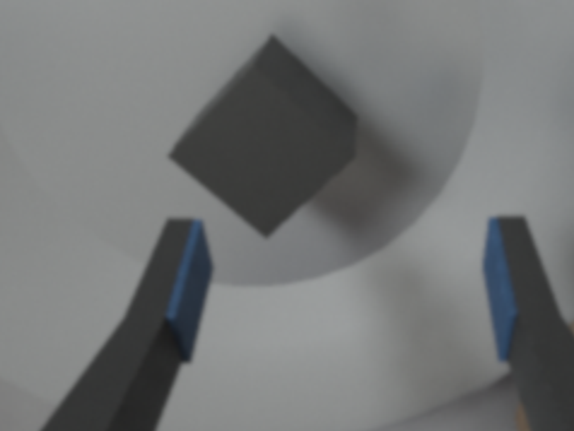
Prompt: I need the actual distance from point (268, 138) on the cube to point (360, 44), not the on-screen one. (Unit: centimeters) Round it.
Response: 4 centimeters

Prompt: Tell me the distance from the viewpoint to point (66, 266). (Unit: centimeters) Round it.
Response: 24 centimeters

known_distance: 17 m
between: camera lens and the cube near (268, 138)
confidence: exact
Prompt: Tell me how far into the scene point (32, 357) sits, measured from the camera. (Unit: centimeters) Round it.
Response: 24 centimeters

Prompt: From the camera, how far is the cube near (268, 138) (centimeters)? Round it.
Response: That 17 m doesn't fit this picture. I'd estimate 17 centimeters.

